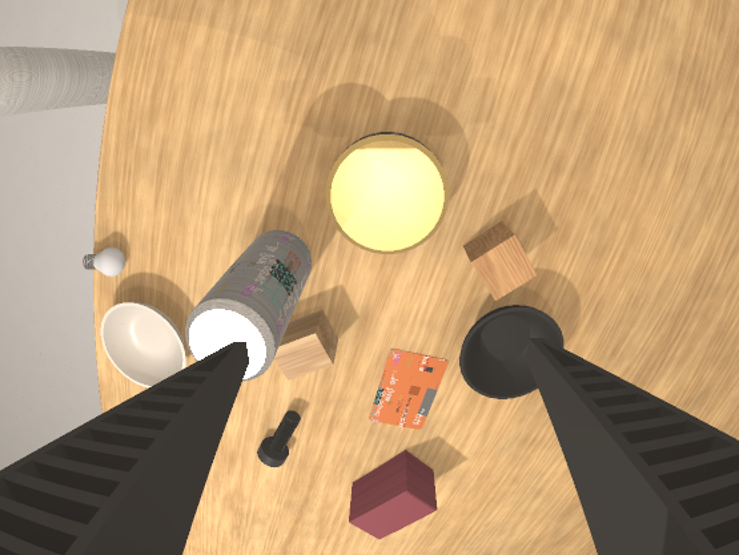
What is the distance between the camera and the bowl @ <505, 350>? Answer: 0.37 m
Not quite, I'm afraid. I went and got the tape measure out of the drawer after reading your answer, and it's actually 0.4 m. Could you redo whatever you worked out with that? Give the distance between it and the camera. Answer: 0.4 m
